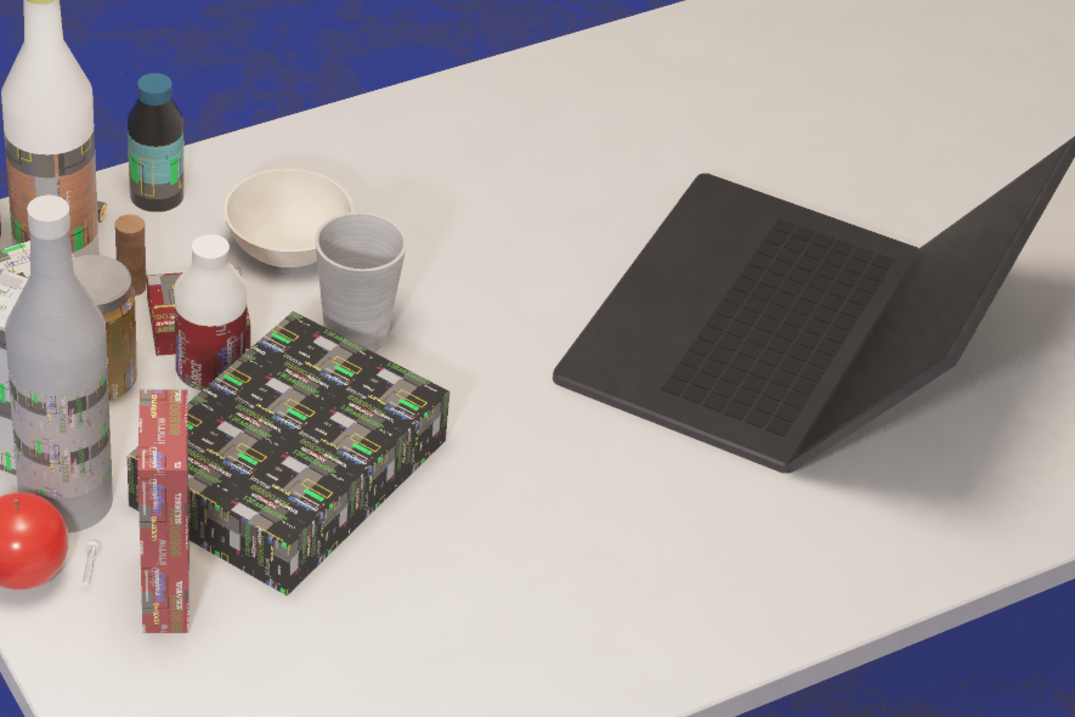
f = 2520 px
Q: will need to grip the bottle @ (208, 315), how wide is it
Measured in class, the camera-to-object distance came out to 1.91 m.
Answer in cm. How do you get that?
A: Distance ≈ 191.0 cm (from the question)
Edges: (175, 317), (245, 317)
Size in pixels = 245 - 175 = 70 px
Real size = distance * size in pixels / focal length = 191.0 * 70 / 2520 = 5.3 cm
